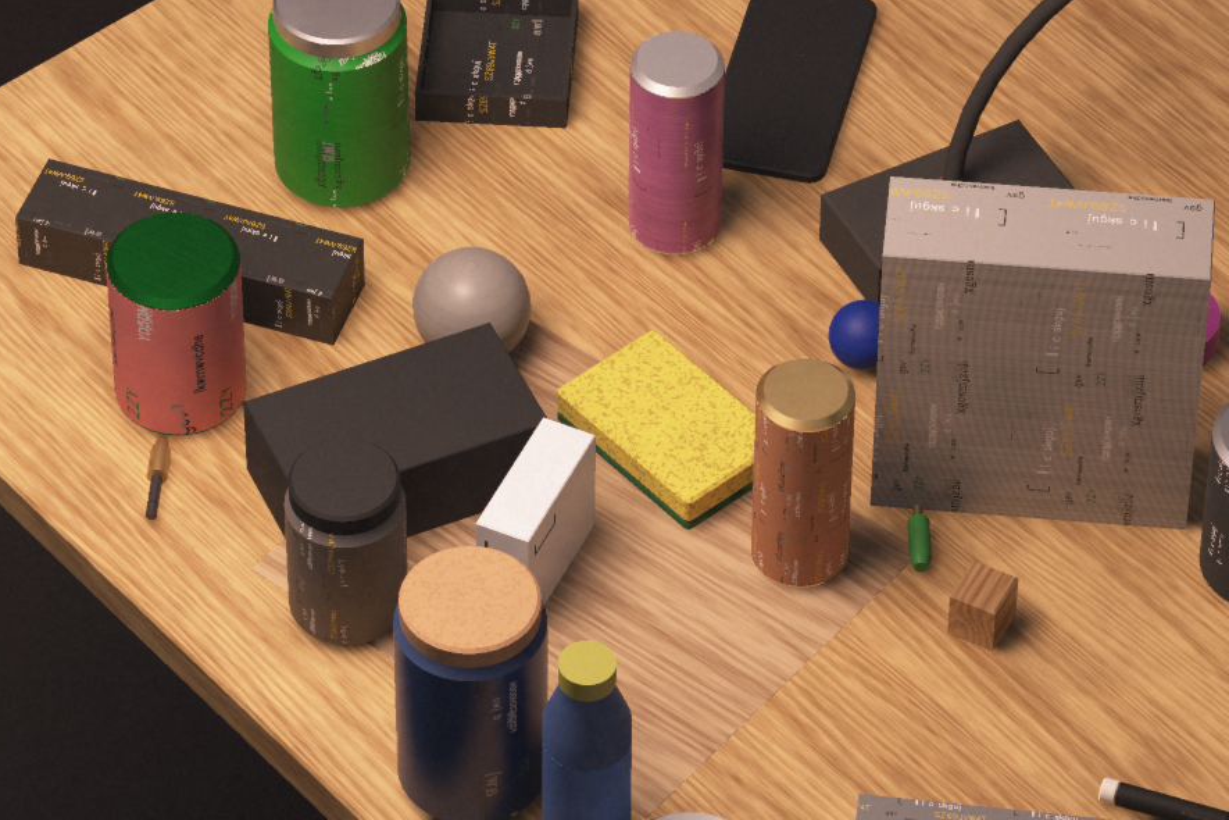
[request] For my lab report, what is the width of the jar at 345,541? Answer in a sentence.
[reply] The width of the jar at 345,541 is 0.2 ft.
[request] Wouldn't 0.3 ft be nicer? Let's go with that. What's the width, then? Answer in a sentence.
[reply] Width-wise, the jar at 345,541 comes in at 0.2 ft.
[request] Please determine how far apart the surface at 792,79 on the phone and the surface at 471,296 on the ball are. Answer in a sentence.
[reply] A straight line from the surface at 792,79 on the phone to the surface at 471,296 on the ball would be 1 ft long.
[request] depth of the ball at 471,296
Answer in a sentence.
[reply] The depth of the ball at 471,296 is 12.1 ft.
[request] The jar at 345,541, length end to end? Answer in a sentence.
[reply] The longest visible dimension of the jar at 345,541 is 0.4 ft.
